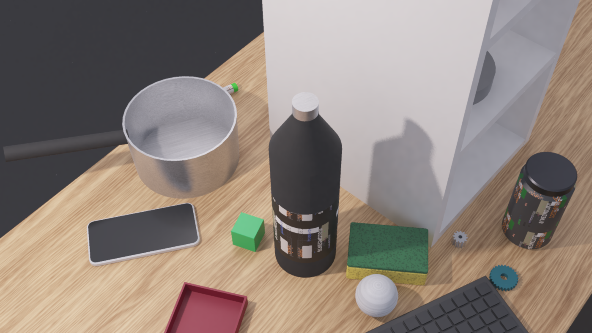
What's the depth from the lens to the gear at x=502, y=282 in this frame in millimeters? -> 1015 mm
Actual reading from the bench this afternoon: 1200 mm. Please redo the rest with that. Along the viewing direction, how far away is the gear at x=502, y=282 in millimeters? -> 1200 mm
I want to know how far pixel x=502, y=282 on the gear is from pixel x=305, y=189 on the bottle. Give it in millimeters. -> 400 mm
